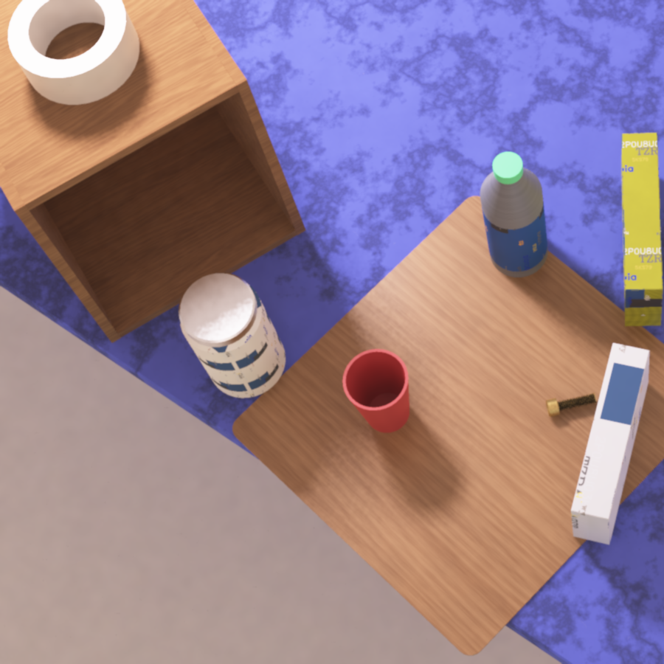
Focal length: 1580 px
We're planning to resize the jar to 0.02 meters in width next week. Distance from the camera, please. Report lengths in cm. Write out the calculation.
Actual span ≈ 8.4 cm
Edge pixels: (196, 355), (267, 314)
Span in pixels = √((267 − 196)² + (355 − 314)²) = 82 px
Depth = focal length × actual span / span in pixels = 1580 × 8.4 / 82 = 161.9 cm
